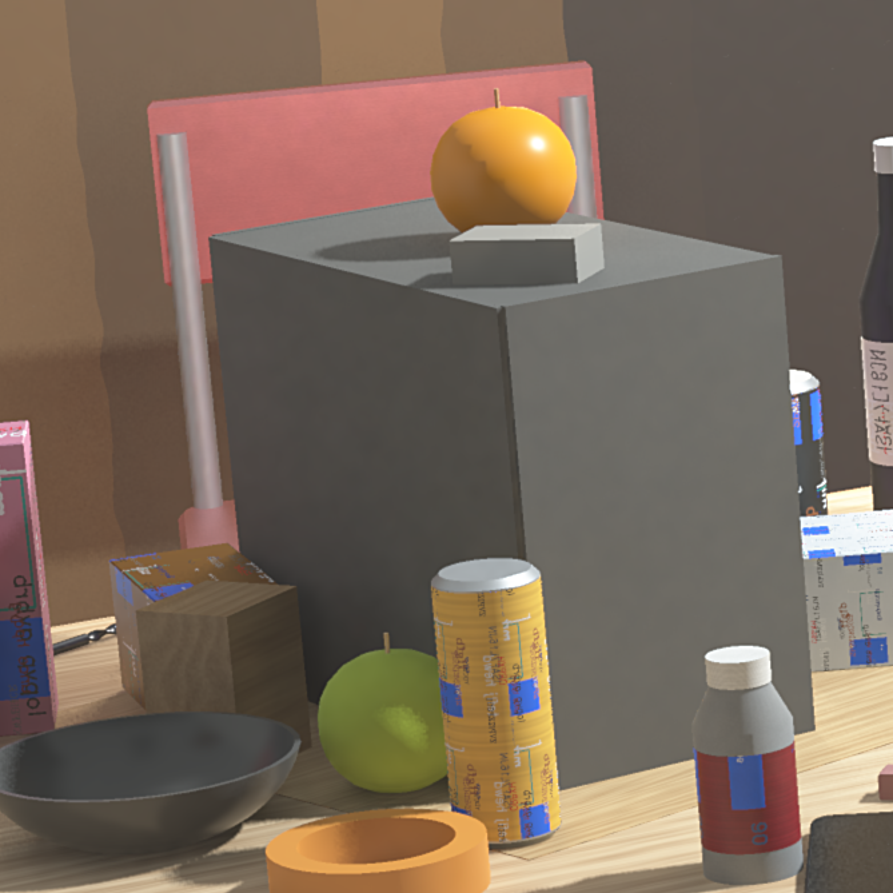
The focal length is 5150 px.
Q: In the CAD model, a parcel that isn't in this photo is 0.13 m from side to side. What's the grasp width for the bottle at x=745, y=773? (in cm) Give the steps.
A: Depth ≈ 240.3 cm
Edge pixels: (696, 769), (794, 761)
Size in pixels = √((794 - 696)² + (769 - 761)²) = 98 px
True size = depth · size in pixels / focal length = 240.3 · 98 / 5150 = 4.6 cm
